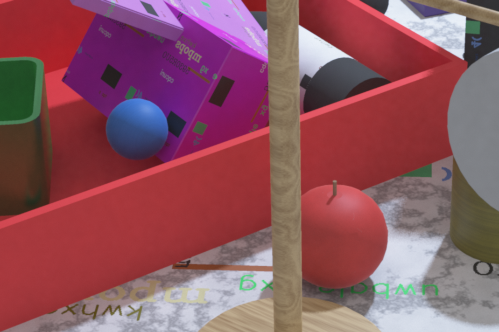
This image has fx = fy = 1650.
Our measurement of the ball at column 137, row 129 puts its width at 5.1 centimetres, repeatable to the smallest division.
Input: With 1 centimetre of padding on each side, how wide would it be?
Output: 7.1 centimetres
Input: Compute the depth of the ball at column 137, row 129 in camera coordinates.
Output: 135.5 centimetres
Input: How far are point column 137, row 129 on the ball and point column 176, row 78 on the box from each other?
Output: 7.3 centimetres
